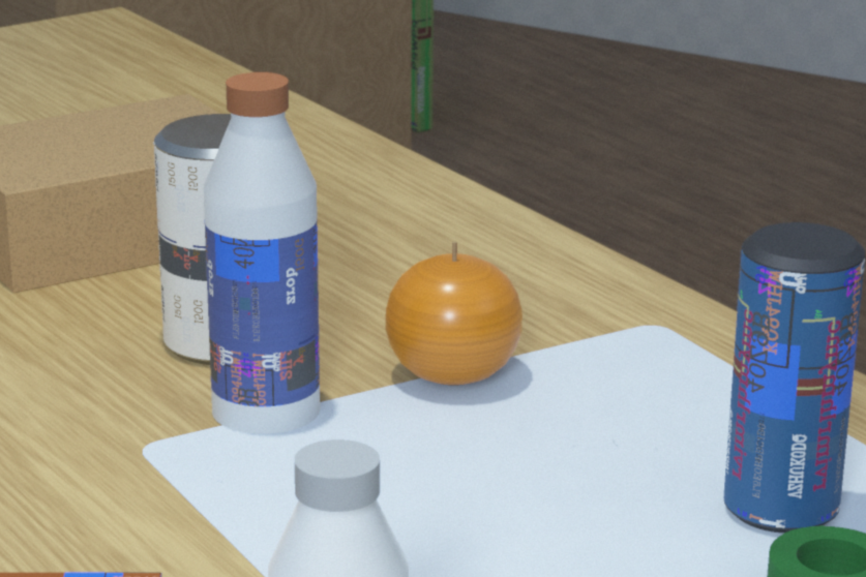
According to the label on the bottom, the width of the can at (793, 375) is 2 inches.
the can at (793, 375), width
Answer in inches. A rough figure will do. 2
